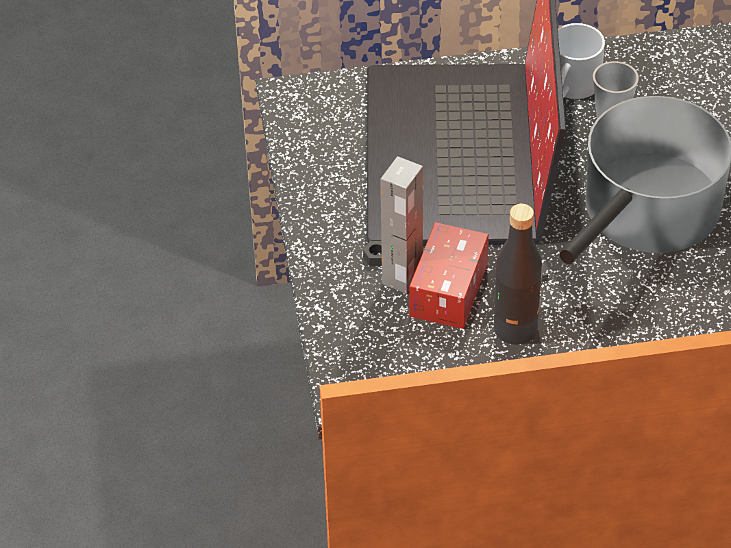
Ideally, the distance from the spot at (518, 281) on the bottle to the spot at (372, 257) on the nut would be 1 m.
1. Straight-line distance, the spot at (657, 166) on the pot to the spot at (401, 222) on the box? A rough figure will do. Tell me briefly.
The distance is about 0.5 m.
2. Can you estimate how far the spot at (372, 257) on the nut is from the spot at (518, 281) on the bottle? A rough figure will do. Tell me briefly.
About 0.3 m apart.
